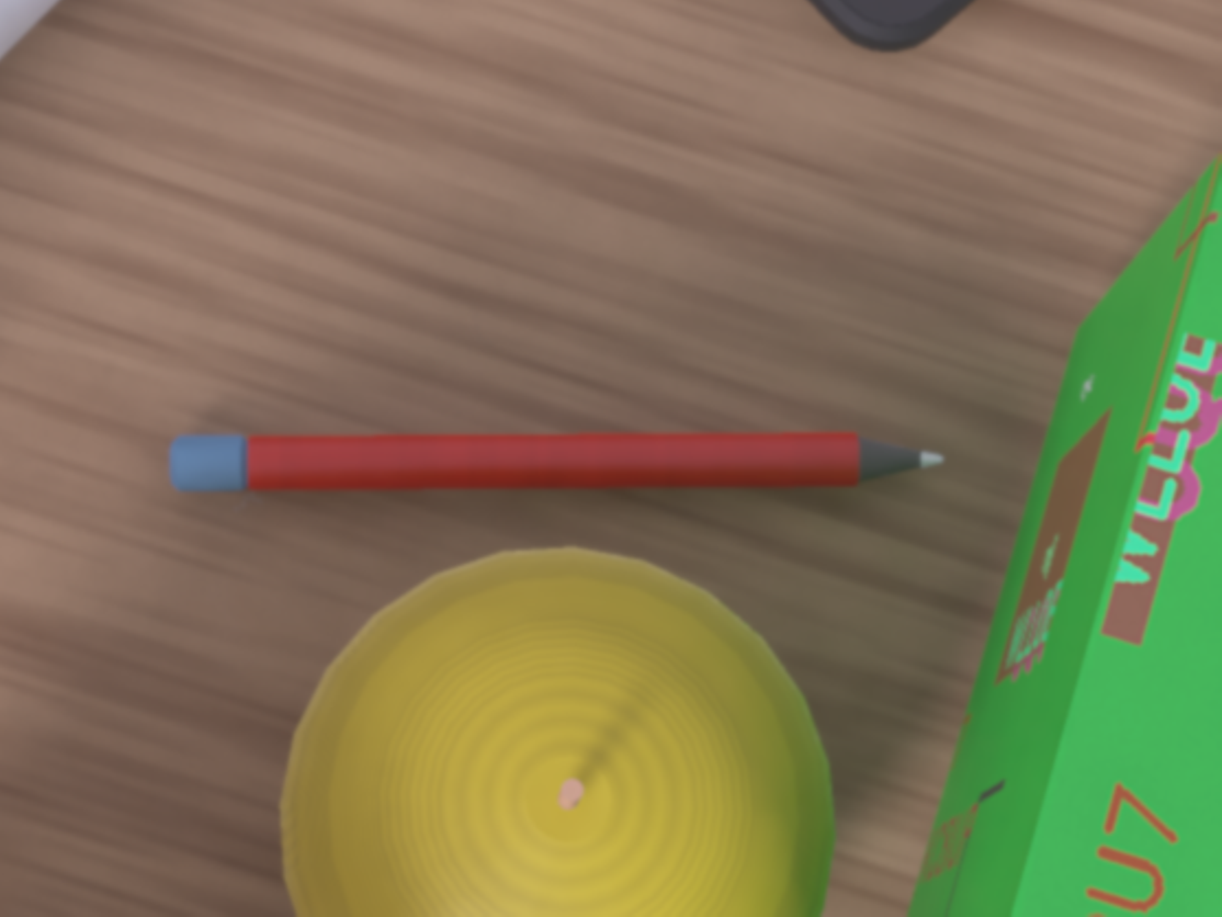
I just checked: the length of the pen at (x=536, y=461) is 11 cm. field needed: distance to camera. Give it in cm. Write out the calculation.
Real span ≈ 11.0 cm (your figure)
Edges: (172, 463), (942, 459)
Span in the image = √((942 − 172)² + (463 − 459)²) = 770 px
Focal length ≈ 3370 px
Depth = focal length × real span / span in the image = 3370 × 11.0 / 770 = 48.1 cm
